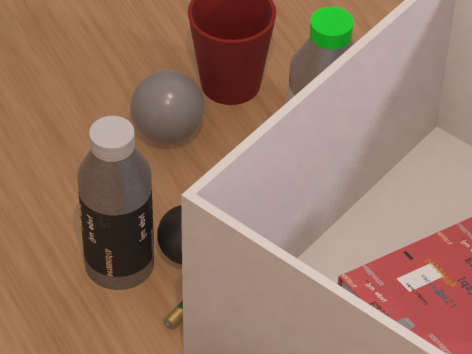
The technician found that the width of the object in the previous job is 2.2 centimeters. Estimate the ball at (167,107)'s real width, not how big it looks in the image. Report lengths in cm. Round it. Something like 6 centimeters.
